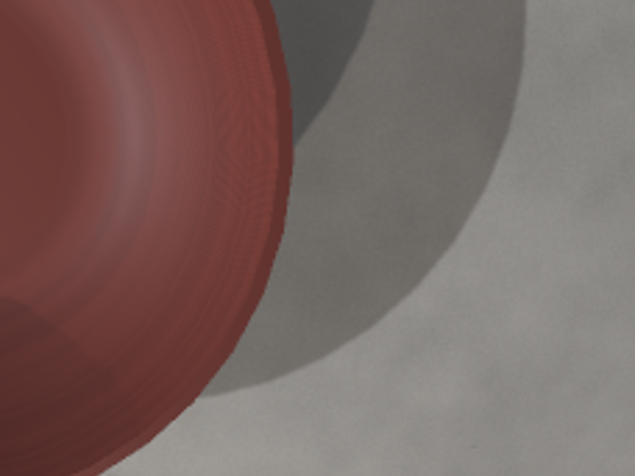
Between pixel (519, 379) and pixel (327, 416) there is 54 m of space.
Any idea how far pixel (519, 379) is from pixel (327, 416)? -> That 54 m doesn't fit this picture. I'd estimate 54mm.
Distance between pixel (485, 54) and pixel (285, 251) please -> About 67mm.
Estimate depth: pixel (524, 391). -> About 244mm.
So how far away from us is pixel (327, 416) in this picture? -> About 234mm.
